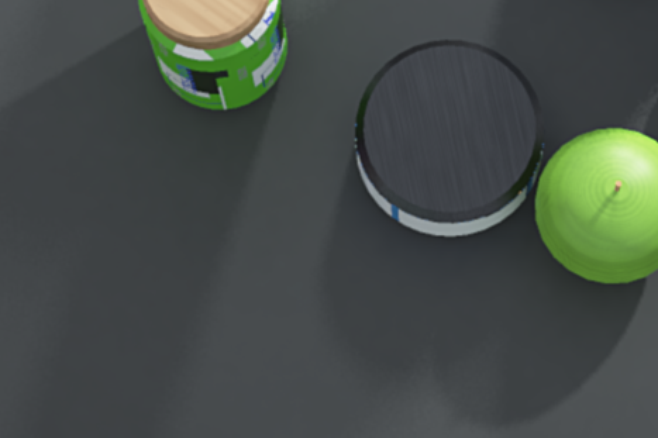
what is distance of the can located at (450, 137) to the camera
1.25 m
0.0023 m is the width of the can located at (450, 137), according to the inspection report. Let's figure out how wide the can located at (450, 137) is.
Roughly 0.08 m. The 0.0023 m figure must have the wrong number or unit.
